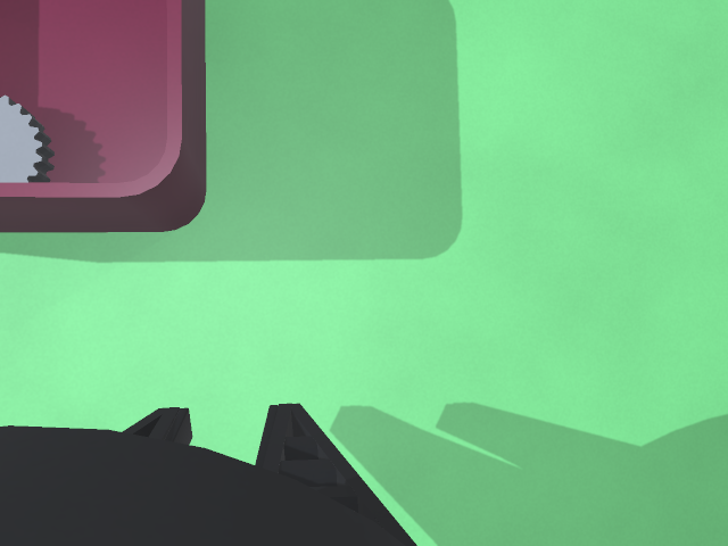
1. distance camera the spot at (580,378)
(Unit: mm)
165
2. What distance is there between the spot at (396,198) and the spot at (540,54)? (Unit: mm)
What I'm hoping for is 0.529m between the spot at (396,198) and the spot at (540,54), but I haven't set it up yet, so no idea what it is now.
55
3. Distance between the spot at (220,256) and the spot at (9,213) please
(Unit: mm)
46
